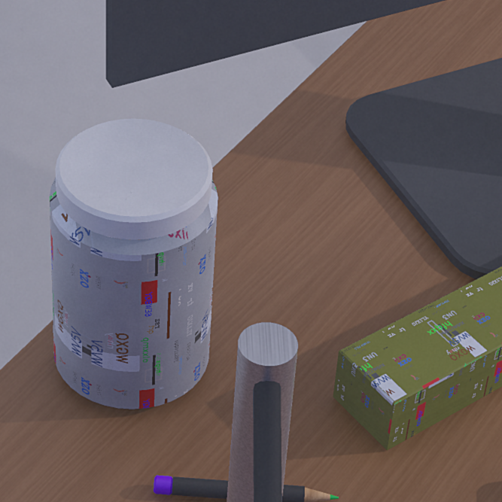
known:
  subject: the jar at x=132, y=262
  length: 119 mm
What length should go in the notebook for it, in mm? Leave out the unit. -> 119
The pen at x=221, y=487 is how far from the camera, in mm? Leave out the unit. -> 712
